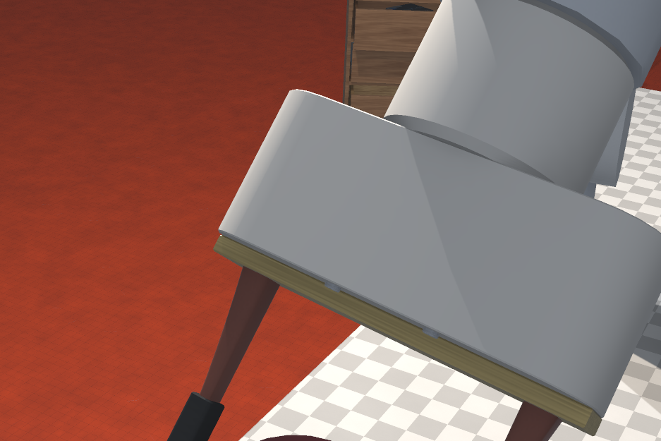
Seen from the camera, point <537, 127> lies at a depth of 30.4 cm.
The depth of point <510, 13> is 31 cm.
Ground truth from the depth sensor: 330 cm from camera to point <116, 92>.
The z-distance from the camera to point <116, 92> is 330 cm.
